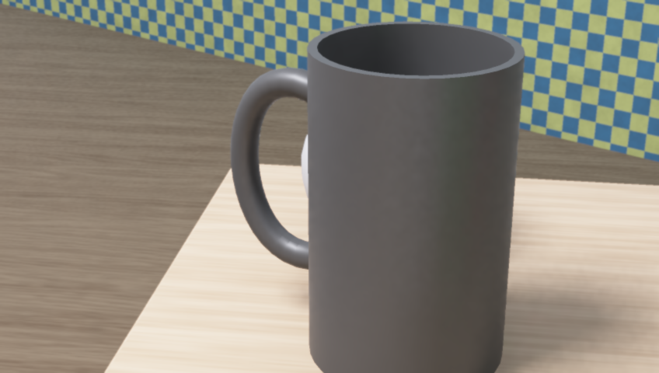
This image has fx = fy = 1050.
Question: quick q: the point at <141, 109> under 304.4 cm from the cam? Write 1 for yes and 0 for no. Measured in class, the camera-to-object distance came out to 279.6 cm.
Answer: 1

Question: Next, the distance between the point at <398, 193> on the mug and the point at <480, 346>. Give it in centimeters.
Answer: about 5.2 cm

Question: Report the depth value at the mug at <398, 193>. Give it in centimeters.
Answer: about 25.4 cm

